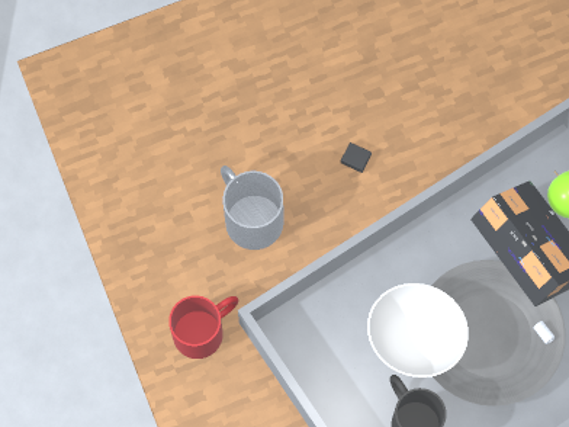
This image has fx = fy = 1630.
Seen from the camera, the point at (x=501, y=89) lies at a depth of 2.54 m.
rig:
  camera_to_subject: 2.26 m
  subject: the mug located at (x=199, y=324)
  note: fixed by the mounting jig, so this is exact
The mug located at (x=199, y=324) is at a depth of 2.26 m.
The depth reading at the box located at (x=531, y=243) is 2.2 m.
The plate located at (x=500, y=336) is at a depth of 2.25 m.
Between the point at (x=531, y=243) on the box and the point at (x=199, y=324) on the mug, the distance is 0.47 m.
